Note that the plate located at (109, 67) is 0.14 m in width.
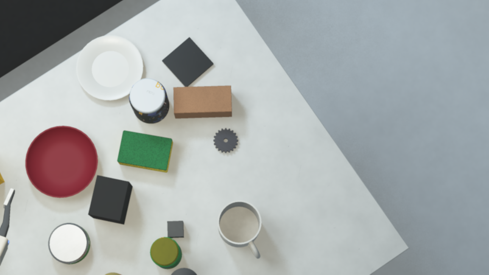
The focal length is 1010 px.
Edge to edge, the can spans 0.09 m.
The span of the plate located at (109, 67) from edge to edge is 0.14 m.
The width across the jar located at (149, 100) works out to 0.08 m.
